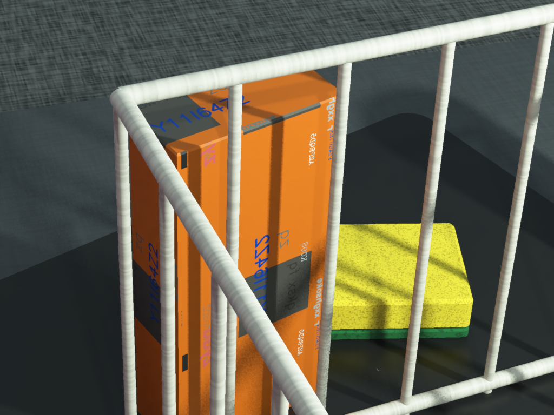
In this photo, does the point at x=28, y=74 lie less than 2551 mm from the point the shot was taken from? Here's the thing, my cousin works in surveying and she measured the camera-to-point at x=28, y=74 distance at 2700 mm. no
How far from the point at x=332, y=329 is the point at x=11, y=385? I get 191 mm.
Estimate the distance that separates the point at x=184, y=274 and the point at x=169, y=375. I get 84 mm.
